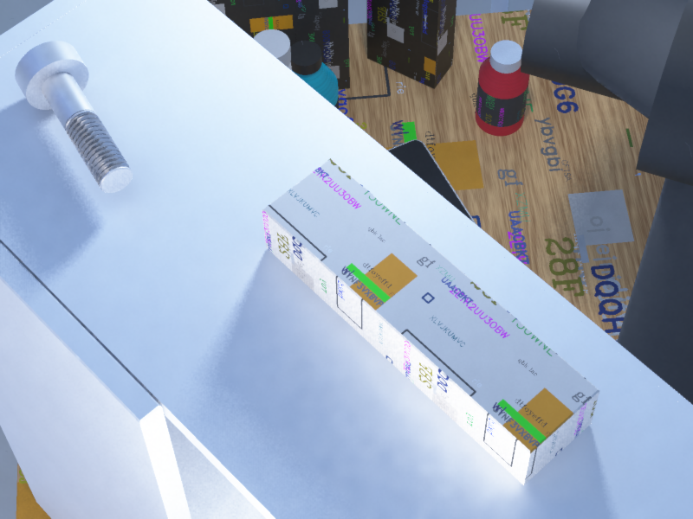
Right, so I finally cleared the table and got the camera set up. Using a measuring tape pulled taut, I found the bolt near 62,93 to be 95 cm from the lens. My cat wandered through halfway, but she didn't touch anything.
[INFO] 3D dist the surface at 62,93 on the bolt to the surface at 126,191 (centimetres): 7
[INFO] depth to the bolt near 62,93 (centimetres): 95
